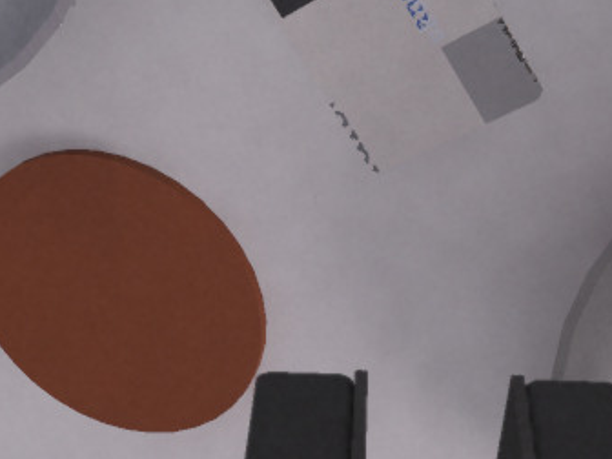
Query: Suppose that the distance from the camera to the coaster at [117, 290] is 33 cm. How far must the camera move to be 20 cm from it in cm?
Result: That would be 13 cm.
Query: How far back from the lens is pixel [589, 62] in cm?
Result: The depth is 24.5 cm.
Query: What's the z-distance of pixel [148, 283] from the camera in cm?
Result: 32.4 cm from the camera.
